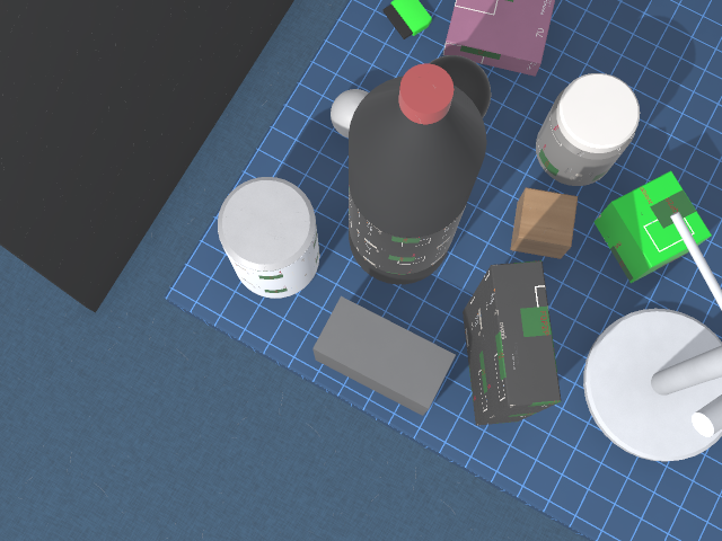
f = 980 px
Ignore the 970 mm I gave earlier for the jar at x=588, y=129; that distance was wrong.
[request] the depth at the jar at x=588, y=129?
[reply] 772 mm
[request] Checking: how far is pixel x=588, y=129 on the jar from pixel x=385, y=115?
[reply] 253 mm
